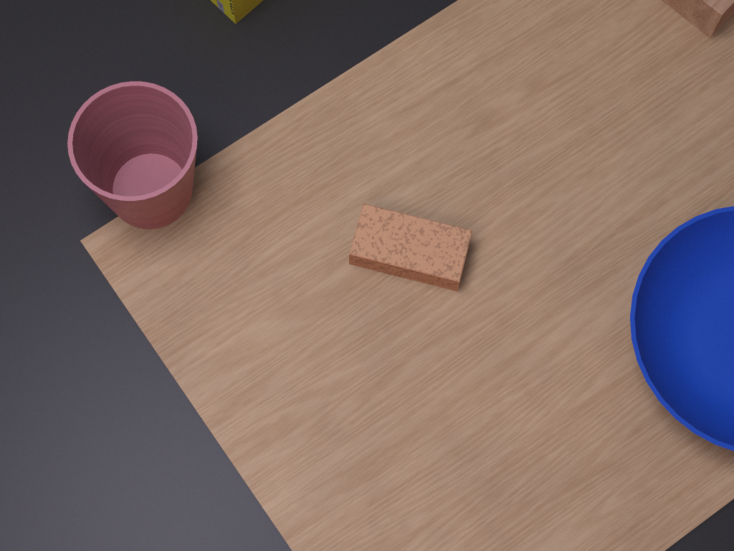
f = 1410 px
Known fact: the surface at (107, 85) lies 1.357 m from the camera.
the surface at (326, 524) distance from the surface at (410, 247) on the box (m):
0.258
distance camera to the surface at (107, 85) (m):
1.357
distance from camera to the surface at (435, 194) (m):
1.325
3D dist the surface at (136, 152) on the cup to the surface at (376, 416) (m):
0.335
